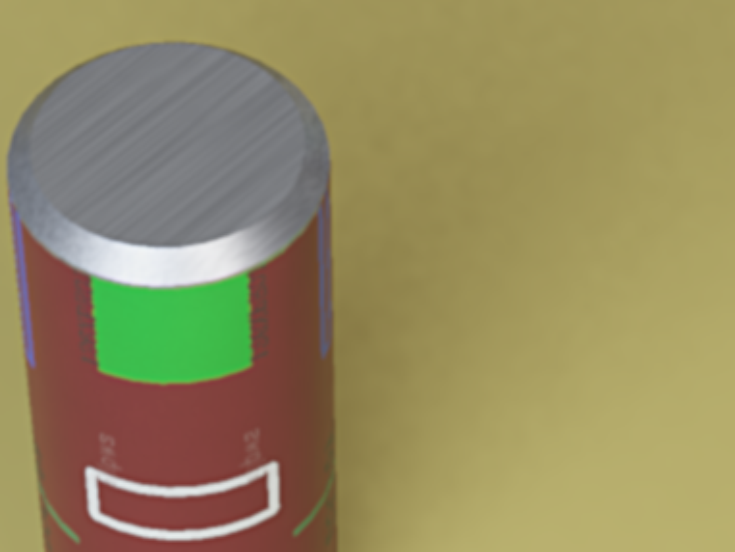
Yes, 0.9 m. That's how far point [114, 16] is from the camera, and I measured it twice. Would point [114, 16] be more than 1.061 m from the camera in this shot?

Nope.

